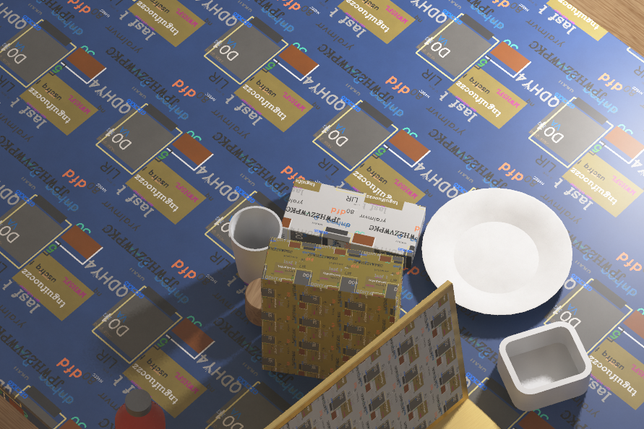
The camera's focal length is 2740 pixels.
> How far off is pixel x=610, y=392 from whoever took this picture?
About 3.33 meters
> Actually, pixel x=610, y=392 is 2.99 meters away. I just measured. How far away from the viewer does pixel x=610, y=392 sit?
2.99 meters
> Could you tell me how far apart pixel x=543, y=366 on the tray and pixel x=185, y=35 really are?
About 0.61 meters
